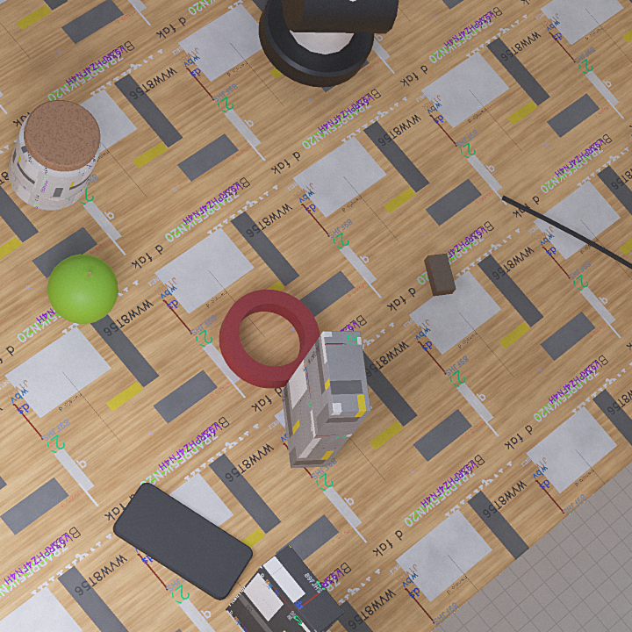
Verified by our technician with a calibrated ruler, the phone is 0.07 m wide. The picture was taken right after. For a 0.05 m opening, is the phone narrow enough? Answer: Nope
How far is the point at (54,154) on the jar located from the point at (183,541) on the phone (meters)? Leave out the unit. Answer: 0.45
